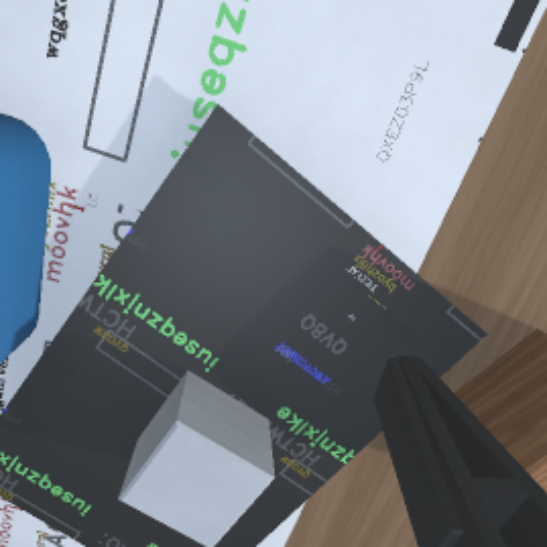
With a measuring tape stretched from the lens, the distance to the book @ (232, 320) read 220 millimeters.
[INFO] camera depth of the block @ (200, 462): 184 millimeters
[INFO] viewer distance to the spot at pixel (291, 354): 227 millimeters
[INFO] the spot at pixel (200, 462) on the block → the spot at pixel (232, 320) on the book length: 66 millimeters
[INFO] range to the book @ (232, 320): 220 millimeters
